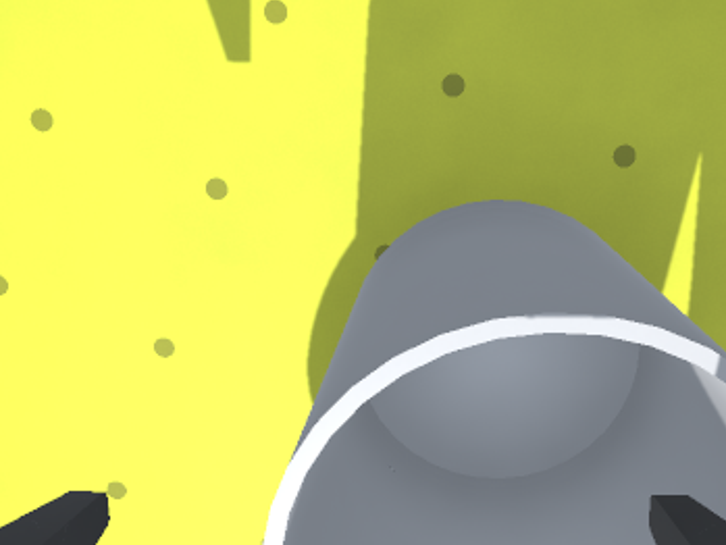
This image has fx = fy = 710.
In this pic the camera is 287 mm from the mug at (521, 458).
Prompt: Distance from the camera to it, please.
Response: The camera is 287 mm from the mug at (521, 458).

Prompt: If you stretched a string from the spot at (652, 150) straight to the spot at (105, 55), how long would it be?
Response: Straight line: 206 mm.

